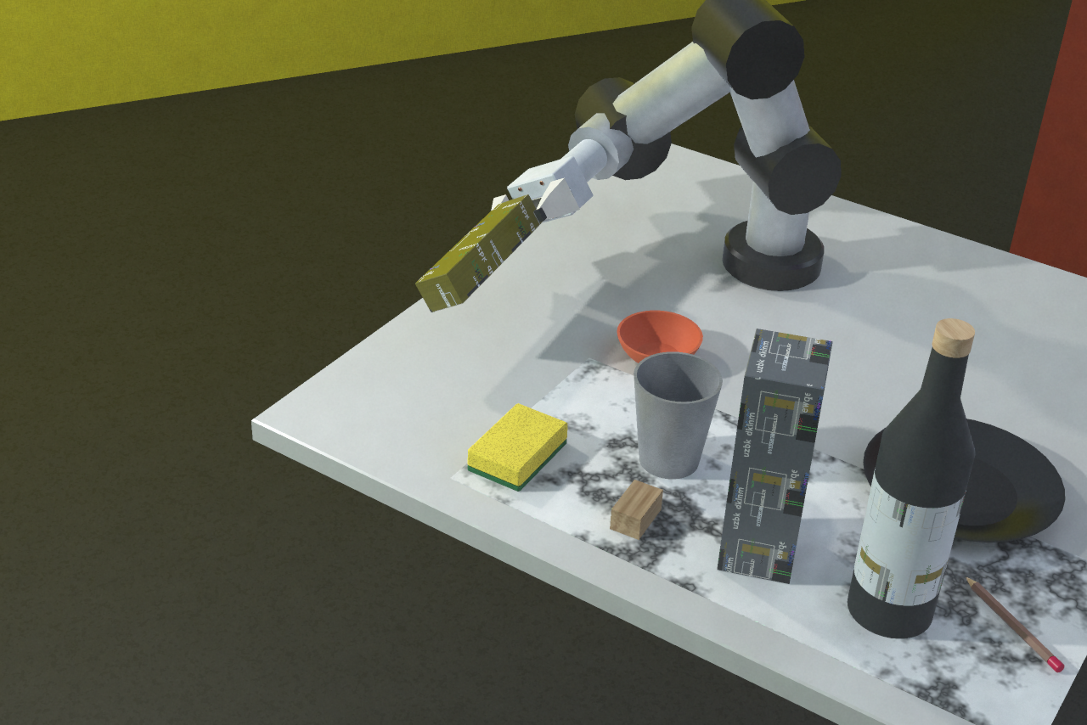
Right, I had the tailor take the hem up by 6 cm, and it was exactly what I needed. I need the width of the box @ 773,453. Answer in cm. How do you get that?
Distance from the camera ≈ 130.4 cm
Edge pixels: (733, 448), (810, 462)
Size in pixels = √((810 - 733)² + (462 - 448)²) = 78 px
Focal length ≈ 1520 px
True size = distance from the camera · size in pixels / focal length = 130.4 · 78 / 1520 = 6.7 cm
